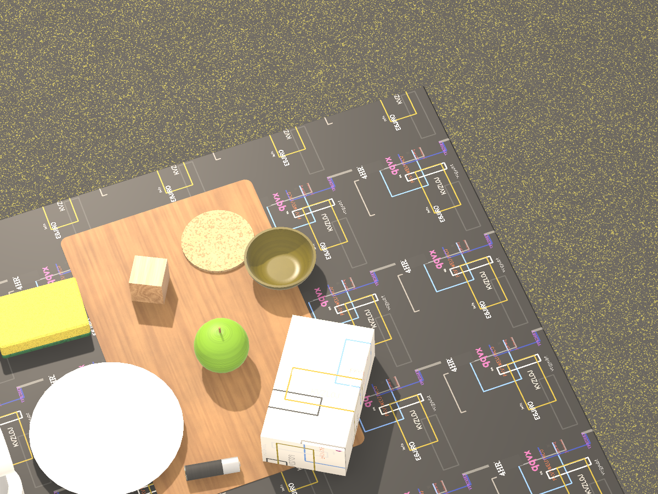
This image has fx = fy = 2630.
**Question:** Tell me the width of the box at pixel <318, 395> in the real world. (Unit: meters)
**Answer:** Roughly 0.11 m.

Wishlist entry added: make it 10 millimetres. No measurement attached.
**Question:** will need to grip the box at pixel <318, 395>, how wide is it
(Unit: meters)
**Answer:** I'd say 0.11 m.

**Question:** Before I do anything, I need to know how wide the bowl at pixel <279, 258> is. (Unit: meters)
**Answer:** Maybe 0.09 m.

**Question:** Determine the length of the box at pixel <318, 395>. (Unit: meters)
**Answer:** Around 0.18 m long.

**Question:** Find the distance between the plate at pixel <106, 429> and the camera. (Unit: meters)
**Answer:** 3.17 m or so.

